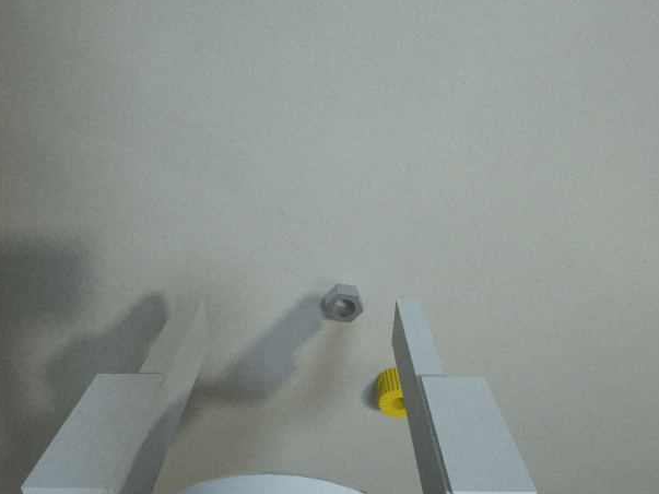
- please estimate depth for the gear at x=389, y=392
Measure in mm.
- 257mm.
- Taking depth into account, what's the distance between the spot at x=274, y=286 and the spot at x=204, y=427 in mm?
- 136mm.
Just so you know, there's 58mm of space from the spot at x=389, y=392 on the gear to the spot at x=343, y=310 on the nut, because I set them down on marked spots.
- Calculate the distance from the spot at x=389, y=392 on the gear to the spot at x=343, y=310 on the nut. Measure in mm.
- 58mm.
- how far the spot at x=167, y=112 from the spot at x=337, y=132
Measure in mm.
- 75mm.
